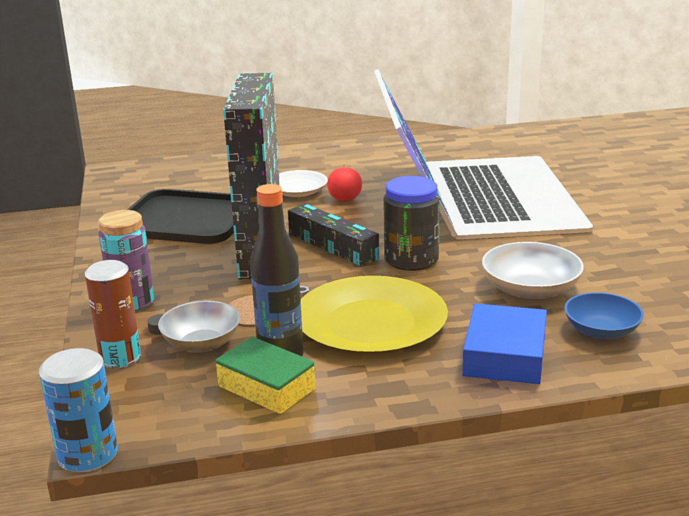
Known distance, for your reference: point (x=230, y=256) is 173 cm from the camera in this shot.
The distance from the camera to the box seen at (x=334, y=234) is 170.4 cm.
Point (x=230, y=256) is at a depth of 173 cm.
